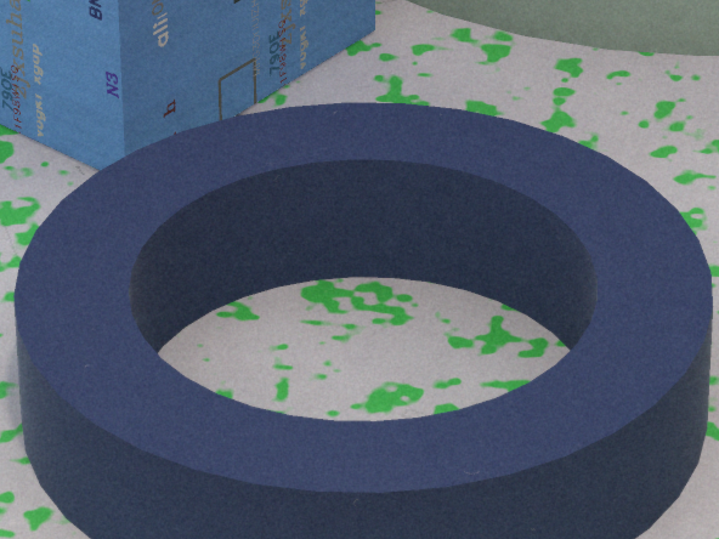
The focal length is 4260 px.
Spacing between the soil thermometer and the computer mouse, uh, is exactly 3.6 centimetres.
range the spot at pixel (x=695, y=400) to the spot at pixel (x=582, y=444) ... 3.3 centimetres.
